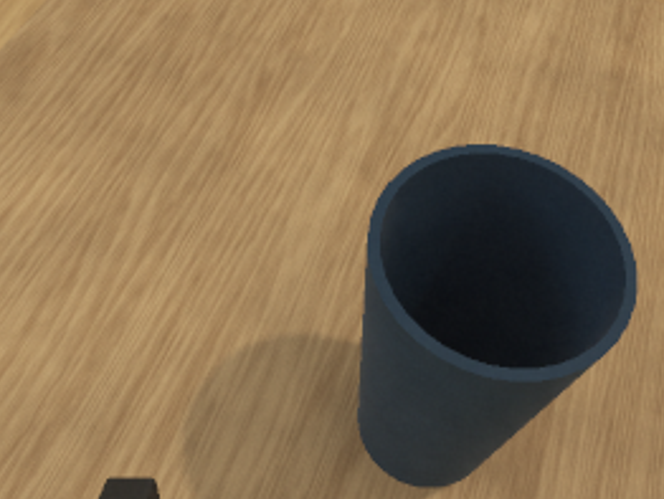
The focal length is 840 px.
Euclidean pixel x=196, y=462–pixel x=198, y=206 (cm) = 9.9
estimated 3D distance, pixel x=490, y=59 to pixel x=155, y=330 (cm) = 20
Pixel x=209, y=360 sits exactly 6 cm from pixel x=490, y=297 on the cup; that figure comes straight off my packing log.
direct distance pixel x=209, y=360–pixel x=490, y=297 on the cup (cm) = 6
